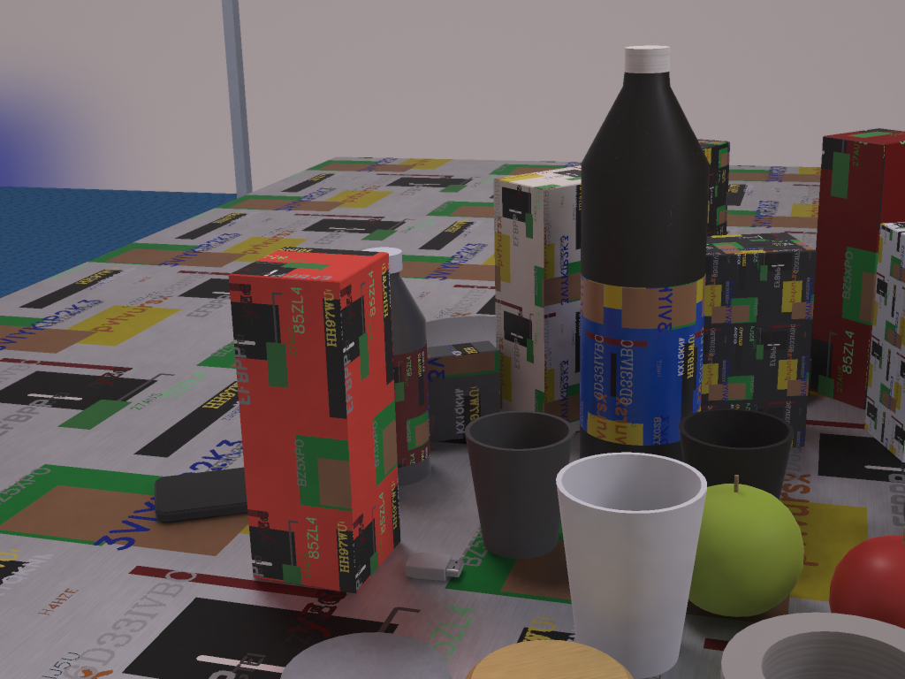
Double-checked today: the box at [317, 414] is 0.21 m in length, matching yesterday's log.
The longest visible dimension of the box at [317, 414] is 0.21 m.
